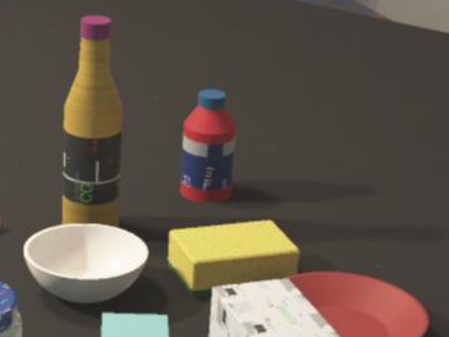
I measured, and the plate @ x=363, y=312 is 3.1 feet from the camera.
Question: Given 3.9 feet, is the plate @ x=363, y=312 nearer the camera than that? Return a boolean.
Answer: True

